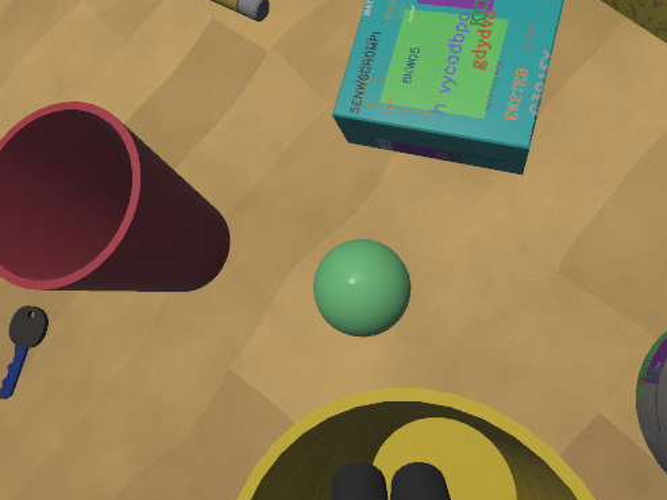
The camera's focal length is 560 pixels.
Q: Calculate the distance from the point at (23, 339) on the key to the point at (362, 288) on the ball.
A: 0.186 m.
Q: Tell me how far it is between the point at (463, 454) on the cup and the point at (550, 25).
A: 0.172 m.
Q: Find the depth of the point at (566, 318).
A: 0.231 m.
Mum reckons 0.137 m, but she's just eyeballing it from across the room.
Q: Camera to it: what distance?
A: 0.231 m.
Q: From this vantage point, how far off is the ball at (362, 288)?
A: 0.212 m.
